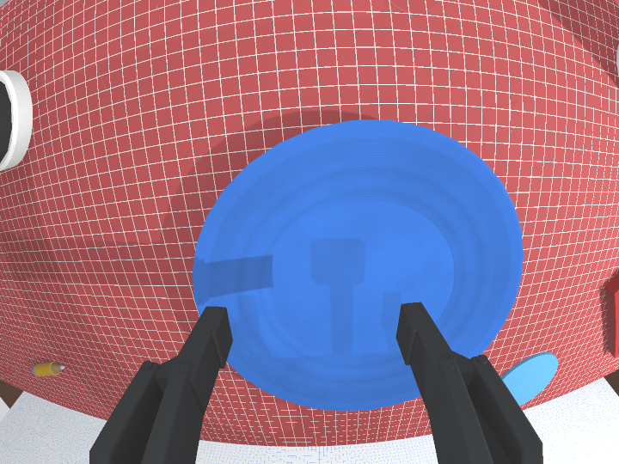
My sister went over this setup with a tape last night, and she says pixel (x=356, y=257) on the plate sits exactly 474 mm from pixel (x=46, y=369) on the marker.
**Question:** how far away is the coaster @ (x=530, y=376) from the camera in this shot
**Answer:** That's 304 mm.

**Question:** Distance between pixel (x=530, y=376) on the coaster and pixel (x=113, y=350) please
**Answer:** I get 535 mm.

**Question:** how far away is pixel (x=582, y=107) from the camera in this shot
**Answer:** Depth: 187 mm.

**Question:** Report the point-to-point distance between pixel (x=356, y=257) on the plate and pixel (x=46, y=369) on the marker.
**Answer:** Straight line: 474 mm.

